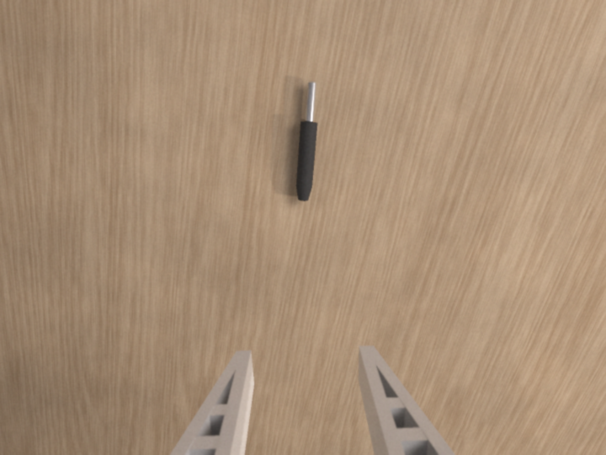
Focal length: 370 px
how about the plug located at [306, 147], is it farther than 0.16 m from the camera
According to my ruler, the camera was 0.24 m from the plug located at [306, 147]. yep
